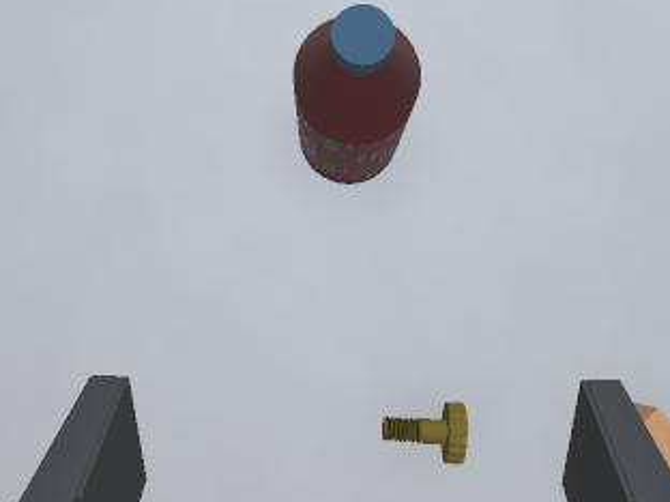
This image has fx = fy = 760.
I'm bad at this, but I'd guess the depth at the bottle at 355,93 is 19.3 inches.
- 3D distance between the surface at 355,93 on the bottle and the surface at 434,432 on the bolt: 9 inches
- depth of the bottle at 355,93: 14.9 inches
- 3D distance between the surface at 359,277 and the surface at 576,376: 6.4 inches
